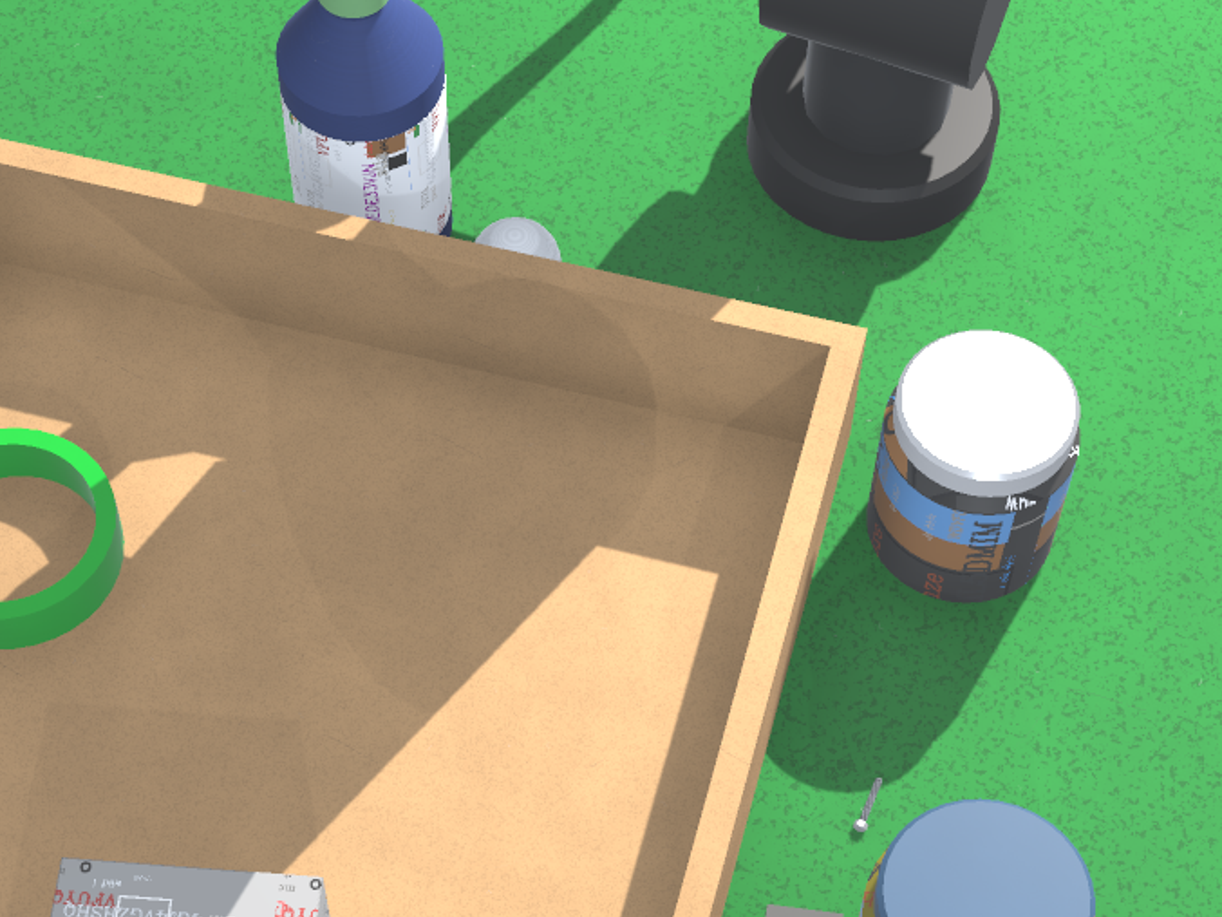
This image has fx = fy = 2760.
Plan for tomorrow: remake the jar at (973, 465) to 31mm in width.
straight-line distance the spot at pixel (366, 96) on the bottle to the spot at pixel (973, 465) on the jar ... 288mm
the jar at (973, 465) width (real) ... 75mm
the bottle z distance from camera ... 1115mm
